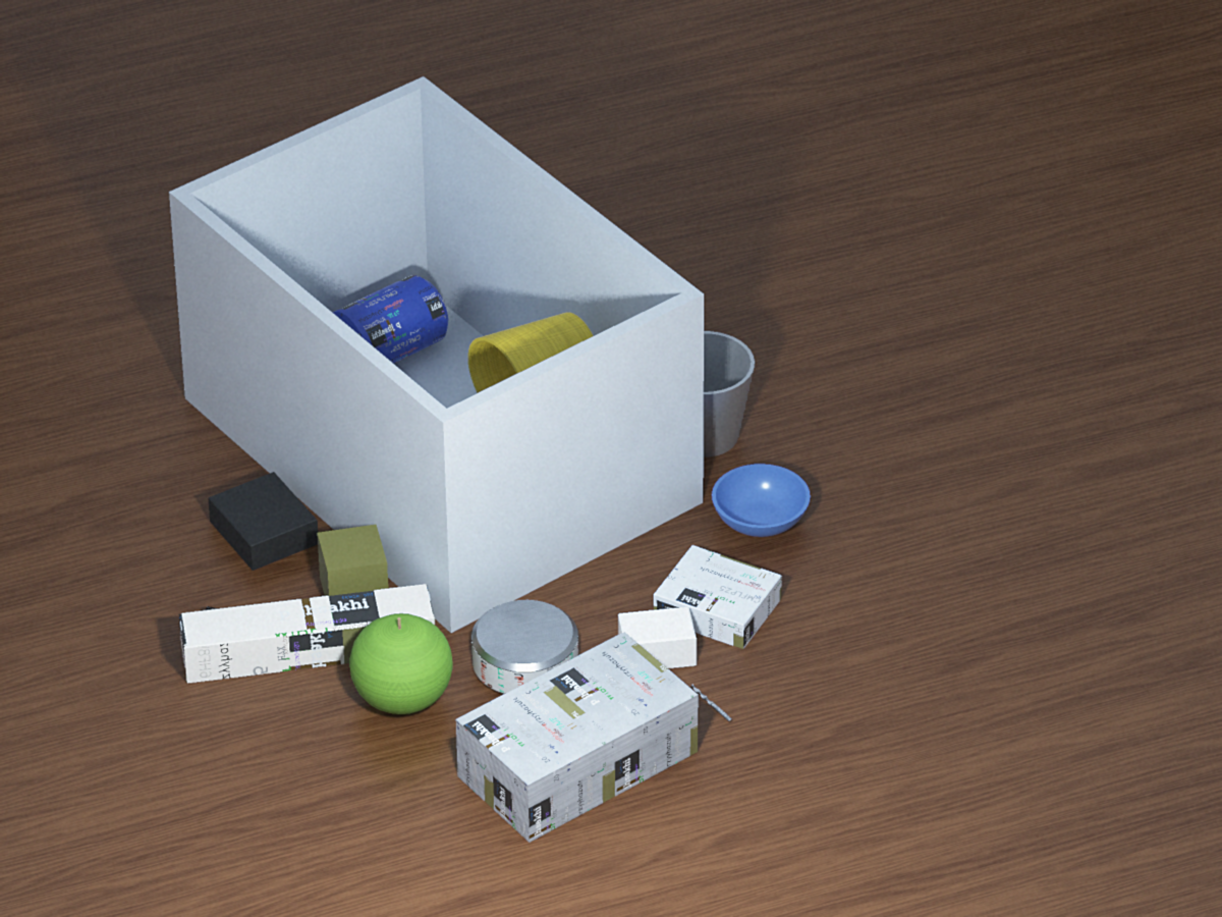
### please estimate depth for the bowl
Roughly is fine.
~4.3 m

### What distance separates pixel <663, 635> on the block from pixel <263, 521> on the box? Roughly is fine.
~0.4 m

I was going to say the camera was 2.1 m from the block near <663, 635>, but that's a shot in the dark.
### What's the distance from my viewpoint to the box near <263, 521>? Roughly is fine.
~4.3 m

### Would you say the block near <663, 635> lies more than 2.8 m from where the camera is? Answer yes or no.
Yes

